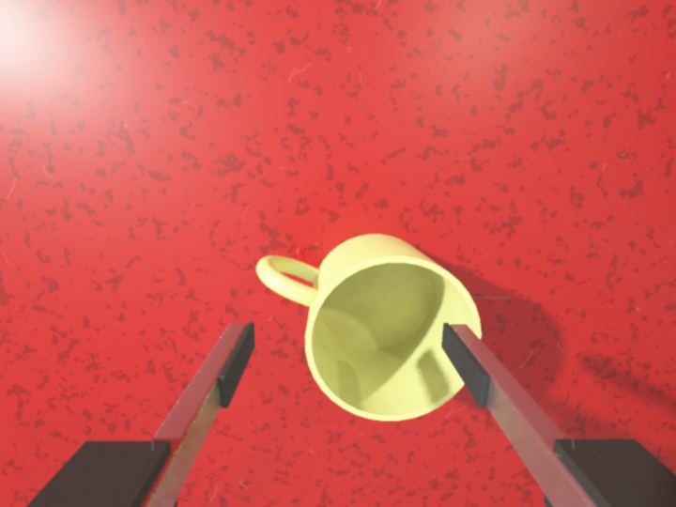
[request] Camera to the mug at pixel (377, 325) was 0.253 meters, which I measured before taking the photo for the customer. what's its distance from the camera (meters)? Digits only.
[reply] 0.253
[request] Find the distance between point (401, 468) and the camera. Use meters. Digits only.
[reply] 0.282
